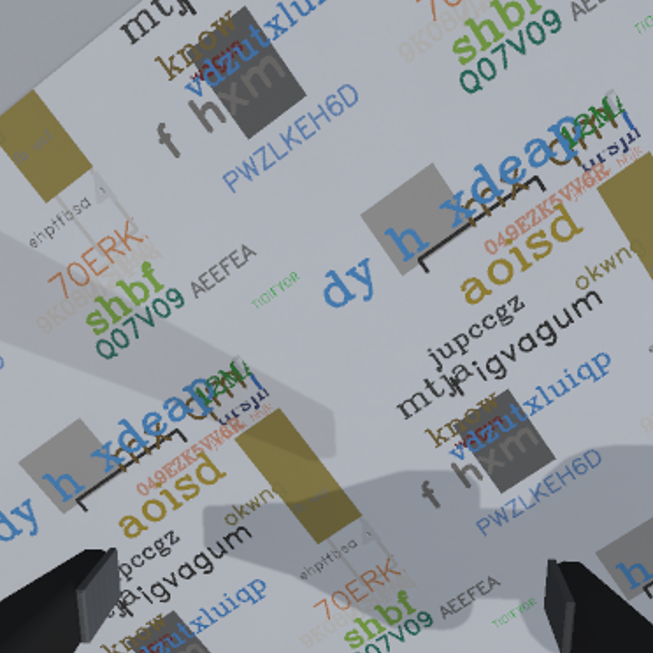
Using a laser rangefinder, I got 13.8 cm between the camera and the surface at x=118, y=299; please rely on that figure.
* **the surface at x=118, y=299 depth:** 13.8 cm
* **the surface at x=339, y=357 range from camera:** 13.7 cm
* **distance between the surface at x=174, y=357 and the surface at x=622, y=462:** 9.8 cm
